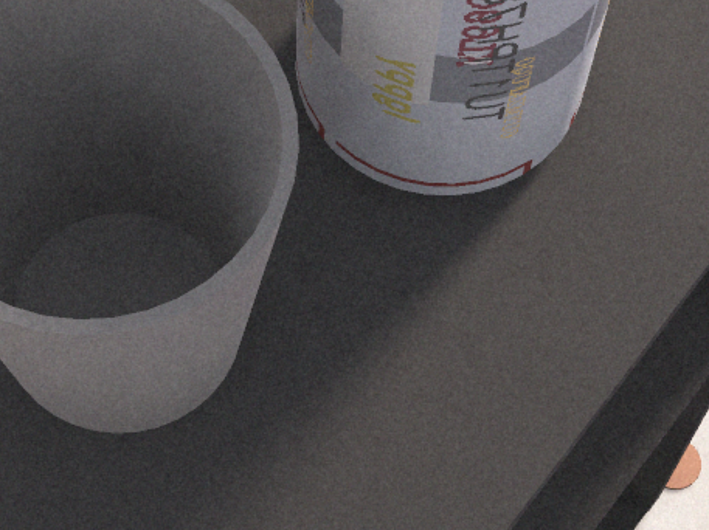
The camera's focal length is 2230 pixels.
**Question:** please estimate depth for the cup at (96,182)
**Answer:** approx. 48.4 cm

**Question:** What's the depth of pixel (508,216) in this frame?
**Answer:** approx. 50.4 cm

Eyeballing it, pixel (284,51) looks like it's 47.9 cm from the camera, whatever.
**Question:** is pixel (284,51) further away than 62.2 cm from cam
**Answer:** no

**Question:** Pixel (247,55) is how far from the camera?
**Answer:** approx. 41.9 cm

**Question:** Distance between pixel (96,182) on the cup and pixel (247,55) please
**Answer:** approx. 7.7 cm

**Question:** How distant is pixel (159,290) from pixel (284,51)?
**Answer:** approx. 6.7 cm

